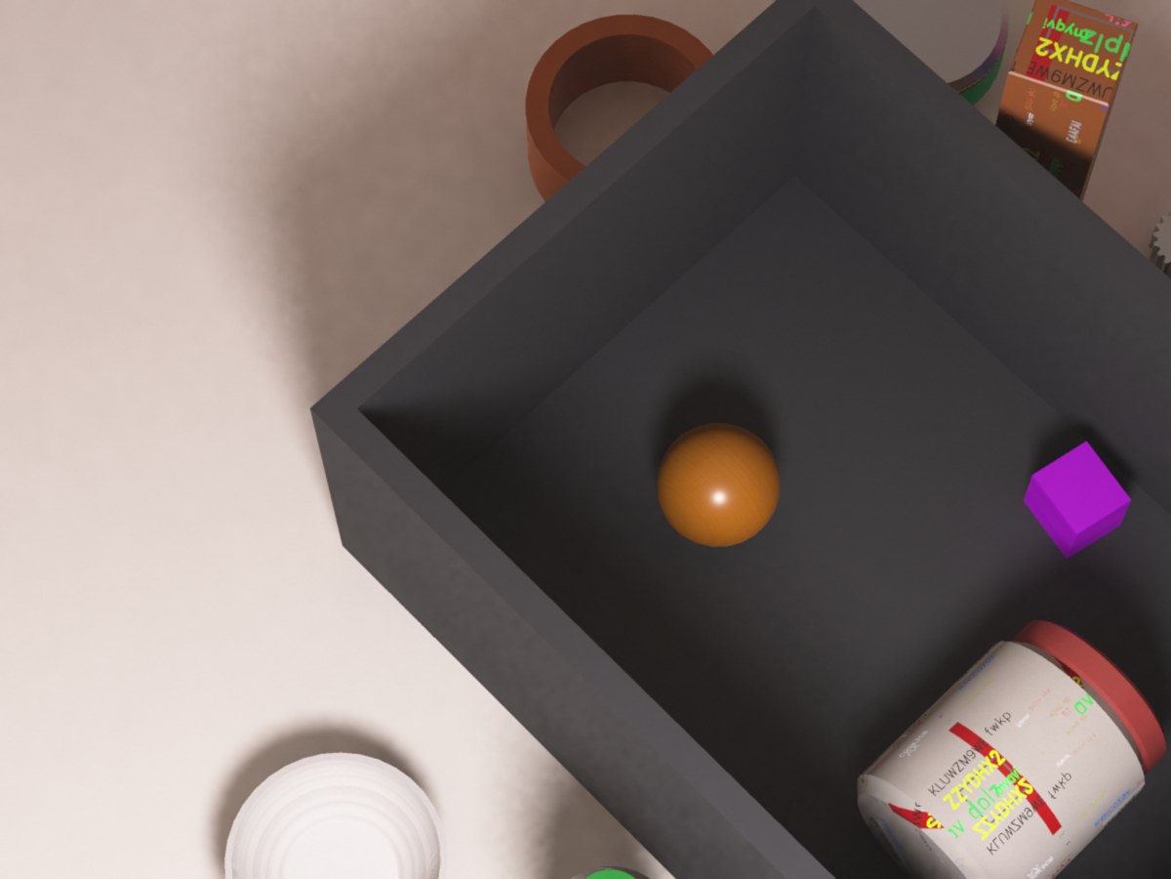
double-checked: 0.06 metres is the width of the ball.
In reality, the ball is 0.06 metres wide.
